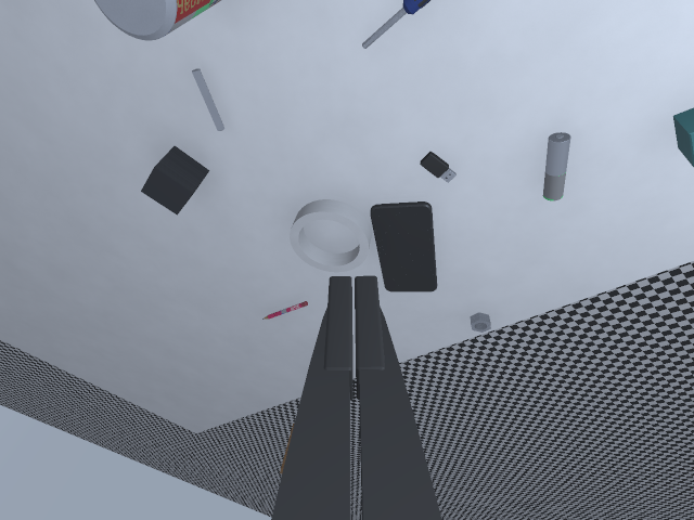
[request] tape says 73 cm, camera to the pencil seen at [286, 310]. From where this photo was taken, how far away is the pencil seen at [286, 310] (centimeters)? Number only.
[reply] 73
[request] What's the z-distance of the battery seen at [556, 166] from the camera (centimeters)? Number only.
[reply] 43.5
